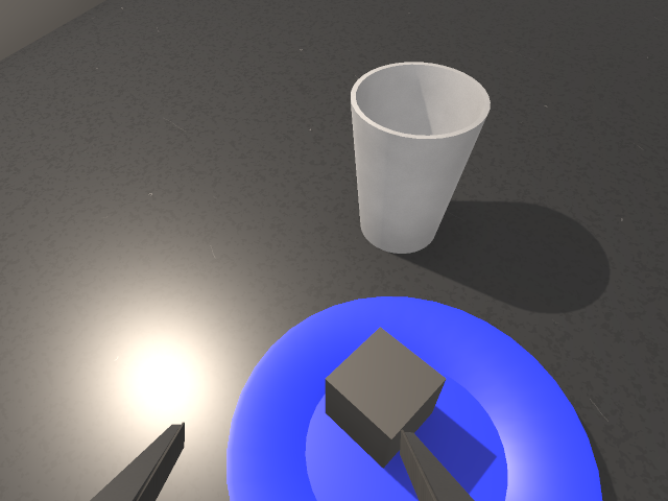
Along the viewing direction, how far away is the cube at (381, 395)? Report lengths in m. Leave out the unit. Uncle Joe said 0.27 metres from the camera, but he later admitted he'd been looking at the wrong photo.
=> 0.232
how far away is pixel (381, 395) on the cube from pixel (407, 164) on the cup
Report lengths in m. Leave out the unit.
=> 0.125
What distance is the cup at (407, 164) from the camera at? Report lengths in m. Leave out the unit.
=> 0.276
